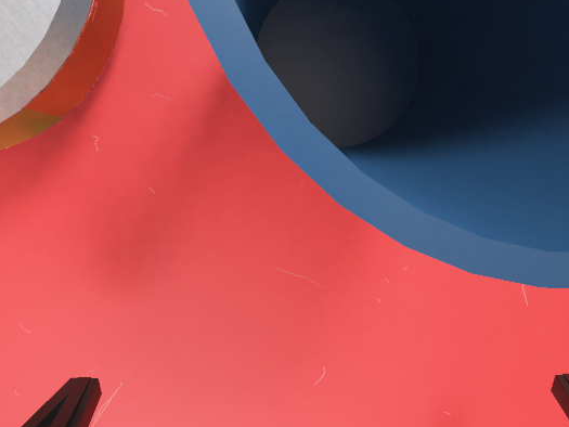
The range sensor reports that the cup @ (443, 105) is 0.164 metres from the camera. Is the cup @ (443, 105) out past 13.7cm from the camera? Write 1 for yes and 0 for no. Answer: 1
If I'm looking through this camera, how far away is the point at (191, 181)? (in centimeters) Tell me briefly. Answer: The point at (191, 181) has a depth from the camera of 19cm.
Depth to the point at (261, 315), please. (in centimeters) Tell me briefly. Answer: The camera is separated from the point at (261, 315) by 19.9cm.
